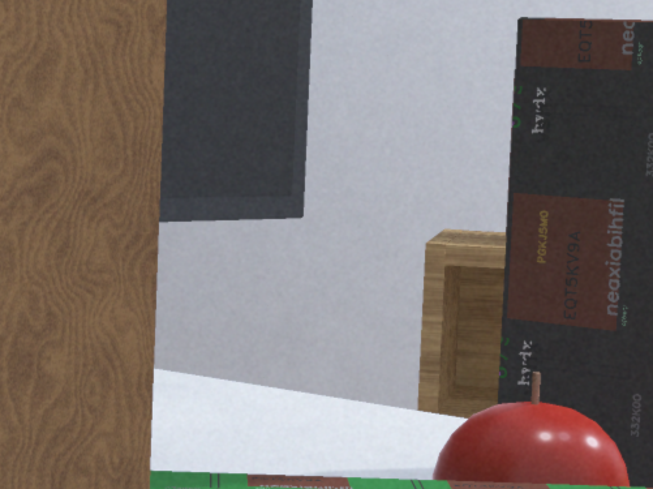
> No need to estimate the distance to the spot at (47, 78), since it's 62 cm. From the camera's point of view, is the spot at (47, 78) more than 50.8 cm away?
yes
